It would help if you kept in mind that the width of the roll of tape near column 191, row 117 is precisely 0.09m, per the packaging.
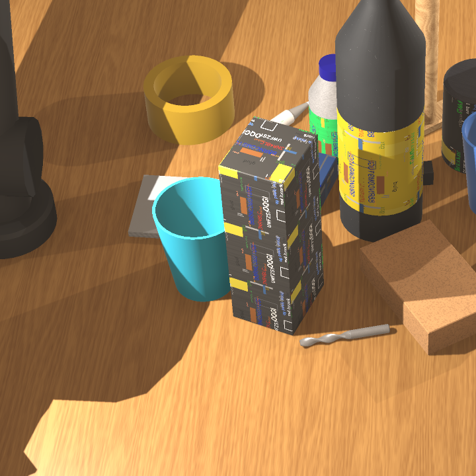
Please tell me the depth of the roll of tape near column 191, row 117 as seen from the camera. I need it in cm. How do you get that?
Real size = 9.0 cm (your figure)
Endpoints: (146, 105), (232, 94)
Apparent size = sqrt((232 - 146)^2 + (105 - 94)^2) = 87 px
Focal length ≈ 1660 px
Distance from the camera = focal length * real size / apparent size = 1660 * 9.0 / 87 = 171.7 cm
